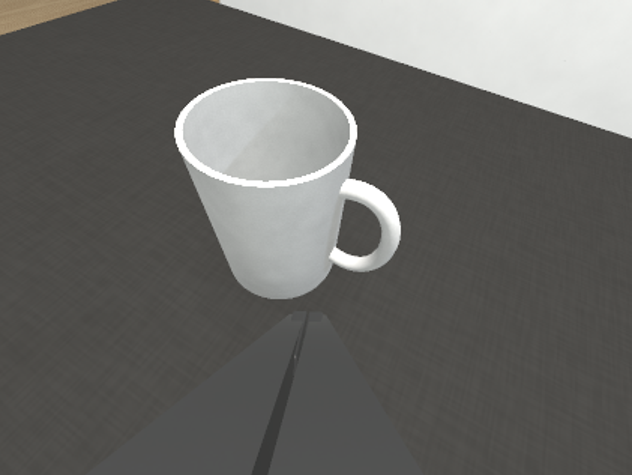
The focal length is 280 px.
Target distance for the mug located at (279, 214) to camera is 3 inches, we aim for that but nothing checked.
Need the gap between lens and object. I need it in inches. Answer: ~4.9 inches
